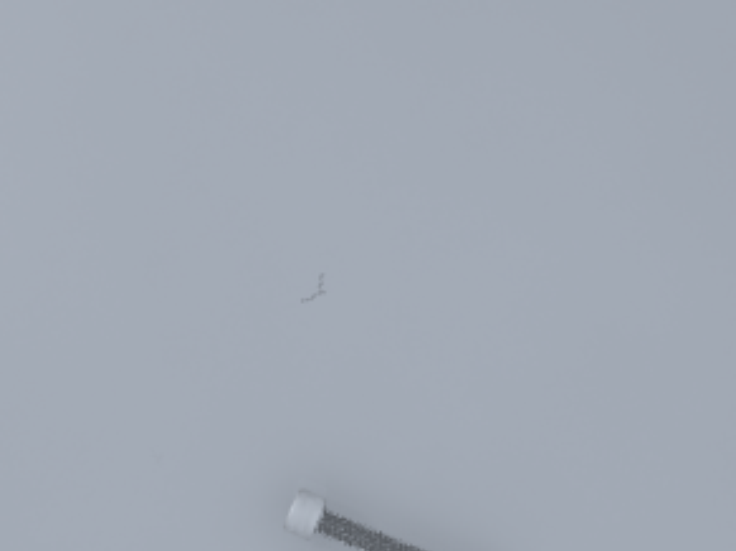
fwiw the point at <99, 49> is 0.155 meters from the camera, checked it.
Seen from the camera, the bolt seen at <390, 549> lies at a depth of 0.147 meters.
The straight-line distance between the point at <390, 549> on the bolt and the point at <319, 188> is 0.037 meters.
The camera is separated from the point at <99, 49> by 0.155 meters.
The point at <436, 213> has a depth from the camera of 0.153 meters.
